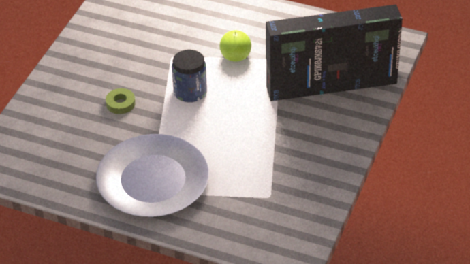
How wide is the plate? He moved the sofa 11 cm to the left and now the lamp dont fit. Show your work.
Depth ≈ 302.5 cm
Opposite edges: (96, 175), (208, 175)
Apparent span = 208 - 96 = 112 px
Focal length ≈ 1340 px
Real span = depth · apparent span / focal length = 302.5 · 112 / 1340 = 25.3 cm
